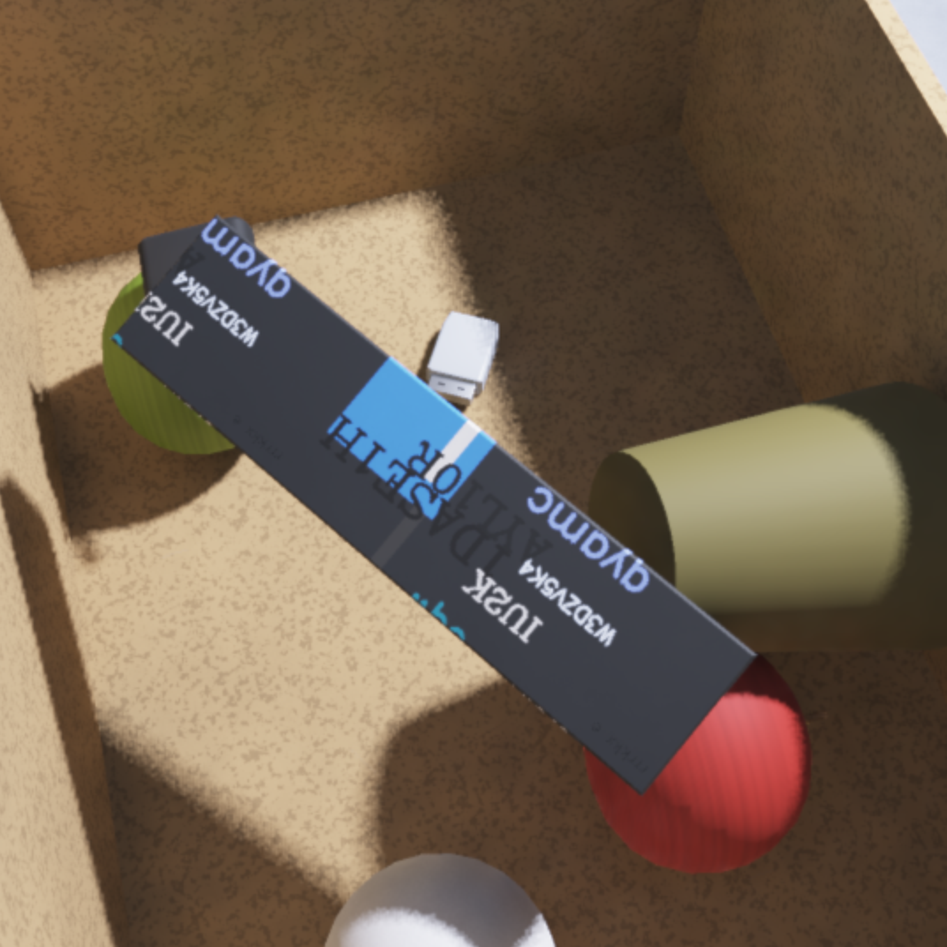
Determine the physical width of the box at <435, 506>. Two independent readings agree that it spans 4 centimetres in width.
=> 4 centimetres
